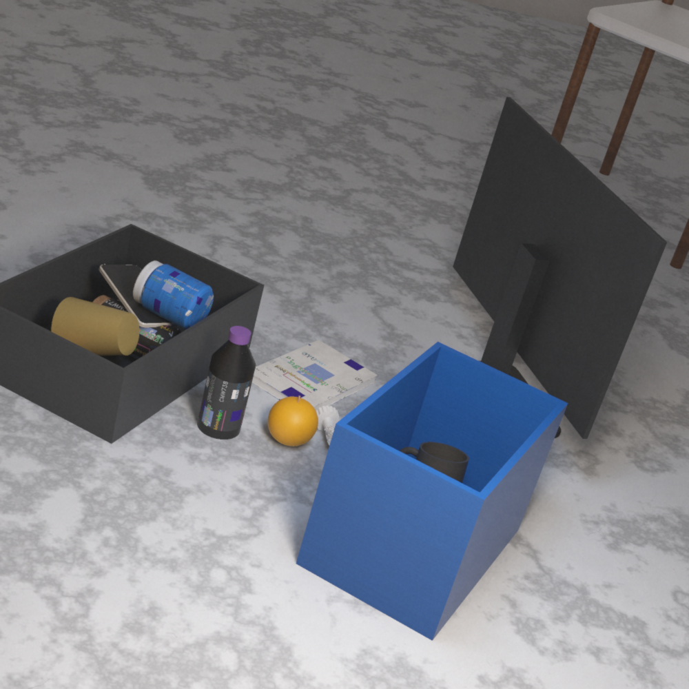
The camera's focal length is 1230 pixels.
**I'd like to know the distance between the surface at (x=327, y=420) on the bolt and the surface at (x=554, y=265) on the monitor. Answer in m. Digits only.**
0.43

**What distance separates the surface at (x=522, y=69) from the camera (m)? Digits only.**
3.98

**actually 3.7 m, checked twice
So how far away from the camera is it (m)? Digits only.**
3.7

